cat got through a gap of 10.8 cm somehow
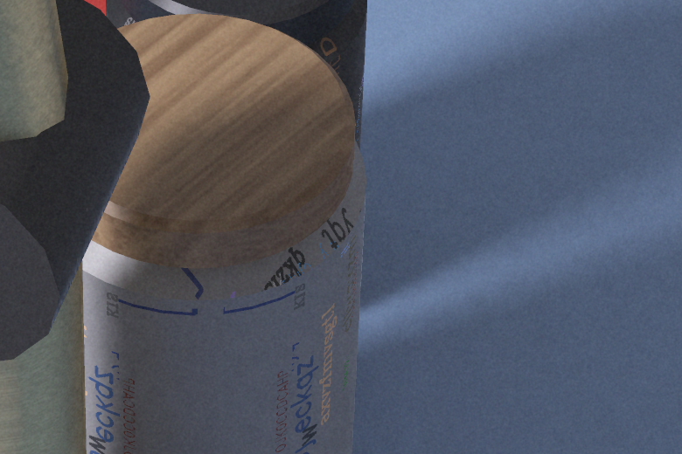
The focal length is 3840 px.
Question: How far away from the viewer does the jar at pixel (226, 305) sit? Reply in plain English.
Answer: The jar at pixel (226, 305) sits about 85.2 cm away.

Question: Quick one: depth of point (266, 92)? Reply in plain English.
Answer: It's about 86.9 cm away.

